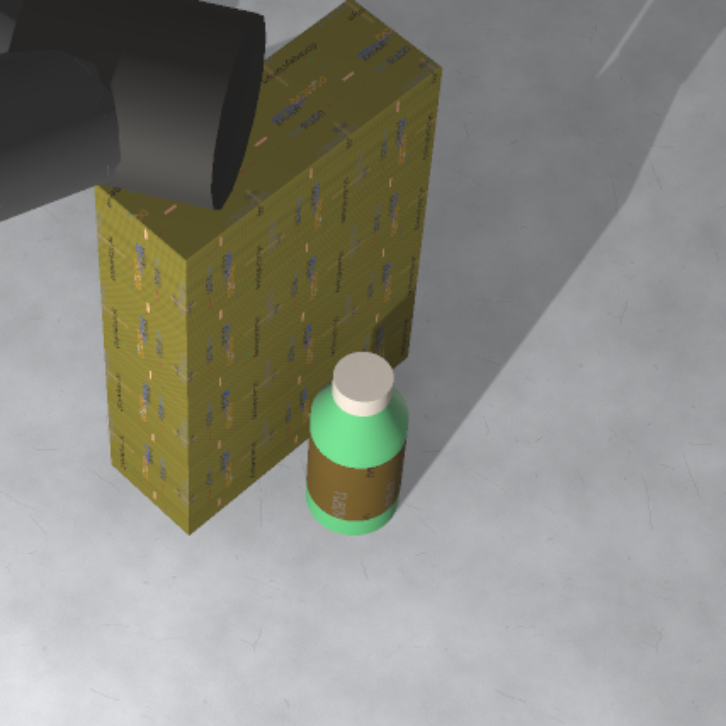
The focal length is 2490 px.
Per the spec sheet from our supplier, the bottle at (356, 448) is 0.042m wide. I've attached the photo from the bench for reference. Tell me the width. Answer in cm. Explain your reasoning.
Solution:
True span: about 4.2 cm (as stated)
Answer: 4.2 cm
